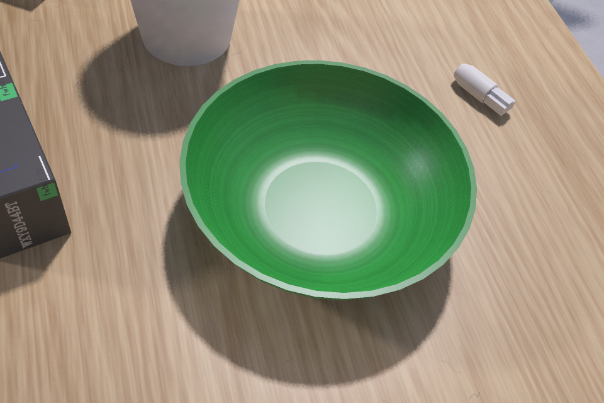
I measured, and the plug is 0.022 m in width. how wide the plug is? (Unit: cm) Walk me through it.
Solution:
True size: about 2.2 cm (your figure)
No estimate is needed, so the answer is 2.2 cm.
